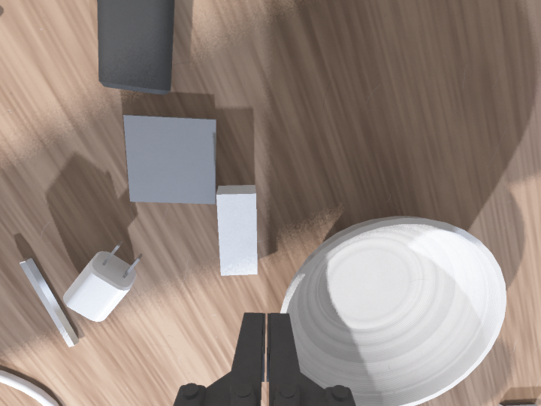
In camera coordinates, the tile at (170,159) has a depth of 0.18 m.
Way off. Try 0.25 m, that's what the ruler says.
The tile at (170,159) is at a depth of 0.25 m.
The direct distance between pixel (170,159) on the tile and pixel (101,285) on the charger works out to 0.1 m.
